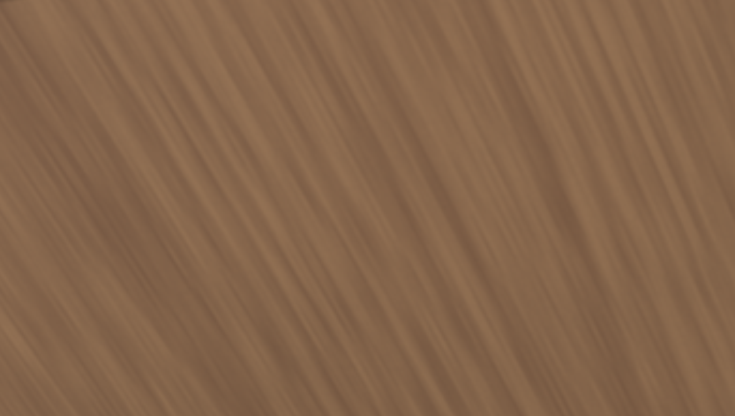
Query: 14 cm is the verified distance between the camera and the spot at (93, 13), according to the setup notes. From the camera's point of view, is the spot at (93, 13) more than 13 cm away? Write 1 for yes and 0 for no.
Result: 1
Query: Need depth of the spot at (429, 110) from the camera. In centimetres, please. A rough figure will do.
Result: ~15 cm
